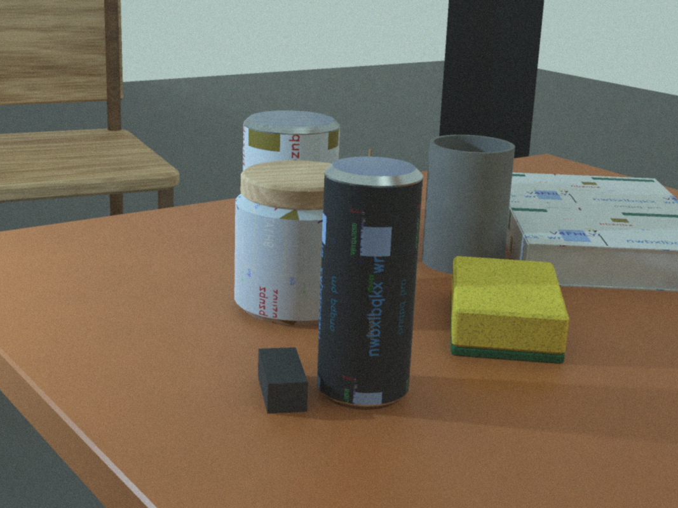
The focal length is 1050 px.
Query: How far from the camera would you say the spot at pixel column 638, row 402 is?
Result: 60.9 centimetres
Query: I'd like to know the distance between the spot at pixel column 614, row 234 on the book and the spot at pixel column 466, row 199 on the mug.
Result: 12.2 centimetres
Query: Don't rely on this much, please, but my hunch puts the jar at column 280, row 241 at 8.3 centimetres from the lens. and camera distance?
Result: 67.6 centimetres
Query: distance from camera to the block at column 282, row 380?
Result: 57.6 centimetres
